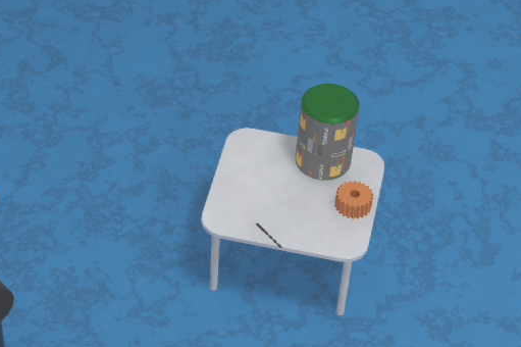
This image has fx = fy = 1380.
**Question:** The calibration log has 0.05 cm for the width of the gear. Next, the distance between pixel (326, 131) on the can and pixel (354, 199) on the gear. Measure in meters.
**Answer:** About 0.09 meters.

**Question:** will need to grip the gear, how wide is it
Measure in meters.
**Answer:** About 0.05 meters, going by the photo. Is 0.05 cm a typo?

